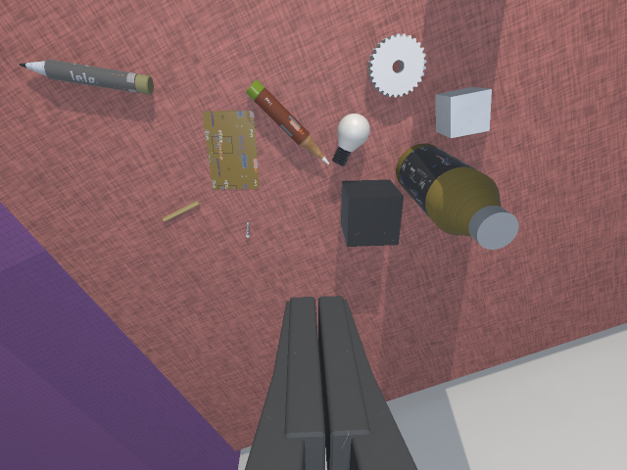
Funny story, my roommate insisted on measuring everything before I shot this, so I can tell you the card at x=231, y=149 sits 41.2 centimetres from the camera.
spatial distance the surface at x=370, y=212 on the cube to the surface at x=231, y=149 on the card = 18.6 centimetres.
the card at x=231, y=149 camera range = 41.2 centimetres.
